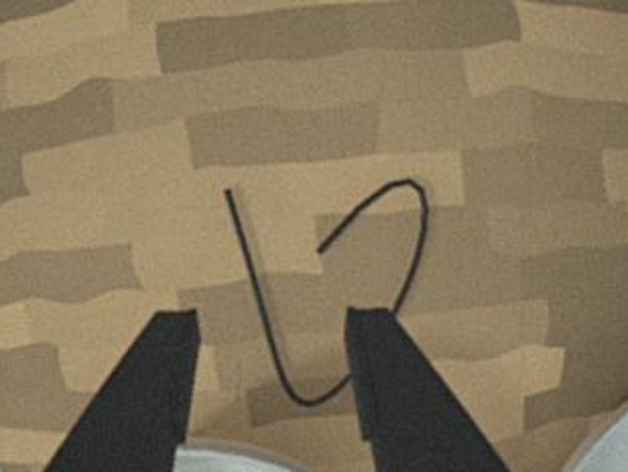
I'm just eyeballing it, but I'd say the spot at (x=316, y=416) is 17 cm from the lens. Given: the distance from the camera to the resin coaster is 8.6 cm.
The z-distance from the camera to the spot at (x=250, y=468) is 23 cm.
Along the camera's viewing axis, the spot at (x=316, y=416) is 23 cm out.
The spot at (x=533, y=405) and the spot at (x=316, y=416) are 13 cm apart.
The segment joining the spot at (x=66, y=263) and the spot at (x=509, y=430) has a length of 27 cm.
